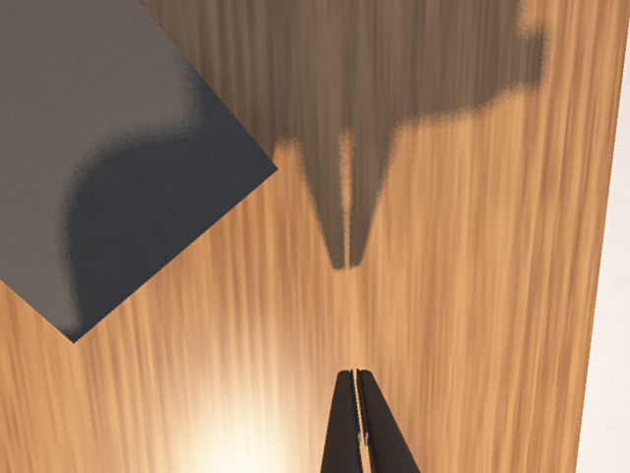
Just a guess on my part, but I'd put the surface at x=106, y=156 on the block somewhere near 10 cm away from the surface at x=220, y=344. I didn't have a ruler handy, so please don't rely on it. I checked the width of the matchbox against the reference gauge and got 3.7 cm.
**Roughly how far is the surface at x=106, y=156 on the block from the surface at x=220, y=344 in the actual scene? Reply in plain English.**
The straight-line distance between the surface at x=106, y=156 on the block and the surface at x=220, y=344 is 8.4 cm.

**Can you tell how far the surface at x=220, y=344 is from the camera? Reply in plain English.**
Seen from the camera, the surface at x=220, y=344 lies at a depth of 13.3 cm.

